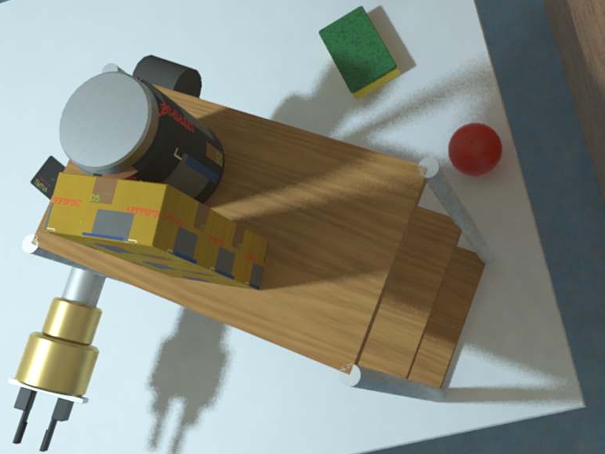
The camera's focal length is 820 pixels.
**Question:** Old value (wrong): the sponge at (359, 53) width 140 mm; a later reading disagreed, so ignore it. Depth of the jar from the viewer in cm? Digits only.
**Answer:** 62.3

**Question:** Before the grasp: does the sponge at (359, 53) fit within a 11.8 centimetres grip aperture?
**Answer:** Yes

